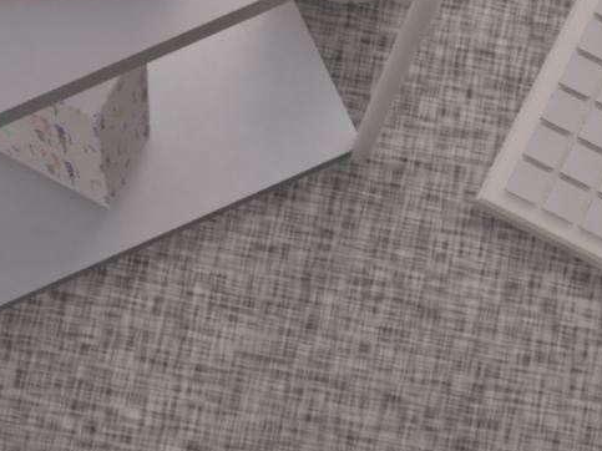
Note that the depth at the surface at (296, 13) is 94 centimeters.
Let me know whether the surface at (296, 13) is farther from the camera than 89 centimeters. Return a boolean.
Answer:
true
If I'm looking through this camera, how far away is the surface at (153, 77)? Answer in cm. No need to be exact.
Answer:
93
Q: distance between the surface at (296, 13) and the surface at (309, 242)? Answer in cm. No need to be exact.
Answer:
12
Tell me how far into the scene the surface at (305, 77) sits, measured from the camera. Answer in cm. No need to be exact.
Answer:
93
